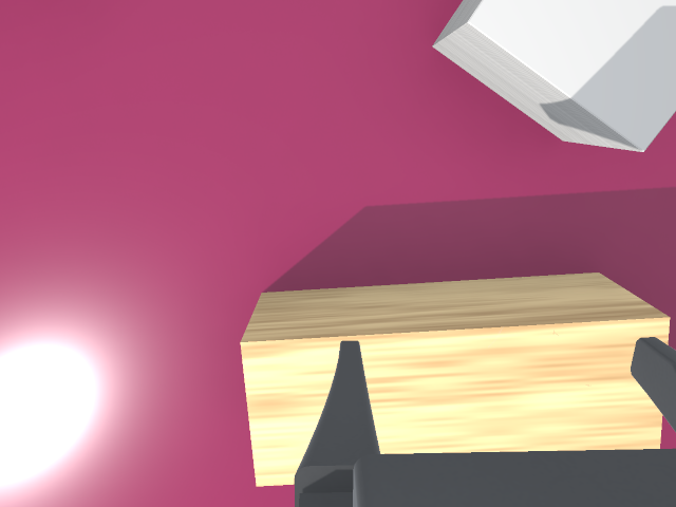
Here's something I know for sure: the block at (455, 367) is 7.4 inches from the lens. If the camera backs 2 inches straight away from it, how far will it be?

9.4 inches

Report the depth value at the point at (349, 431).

3.7 inches

